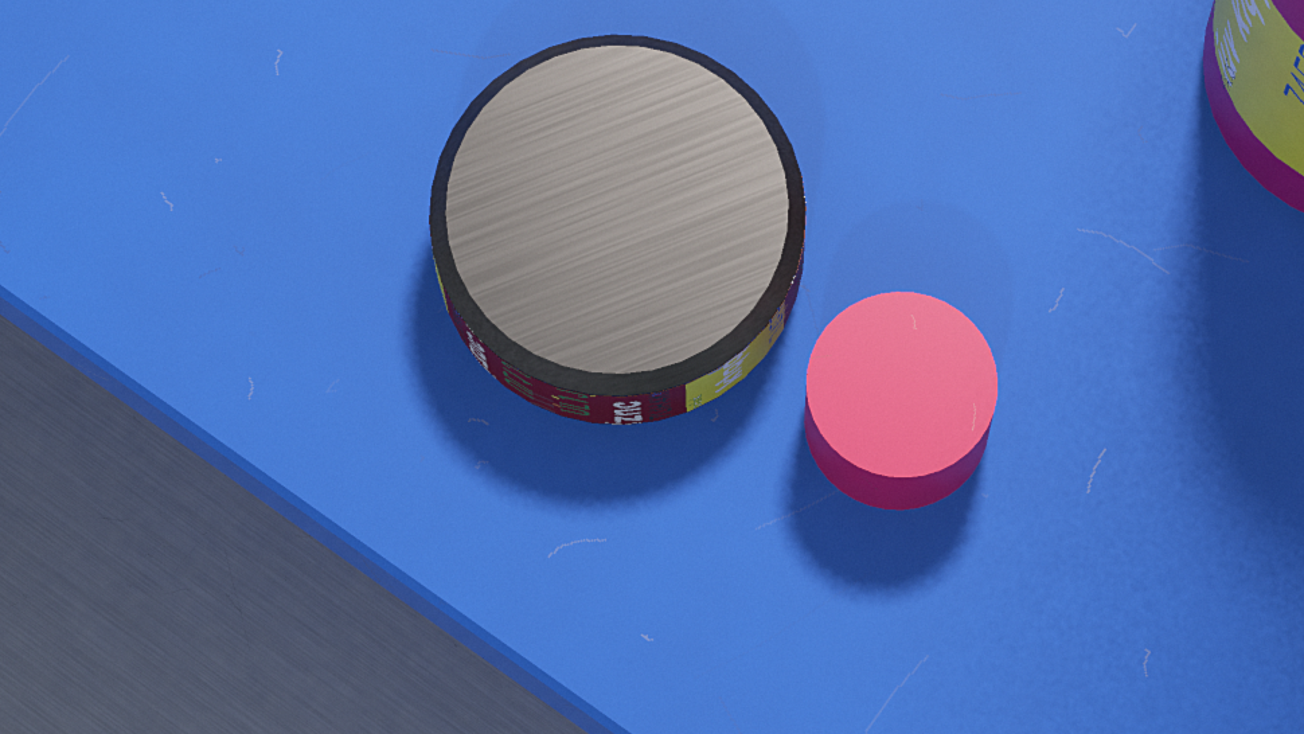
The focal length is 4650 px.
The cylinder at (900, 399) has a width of 42 mm.
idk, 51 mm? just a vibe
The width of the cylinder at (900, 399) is 42 mm.
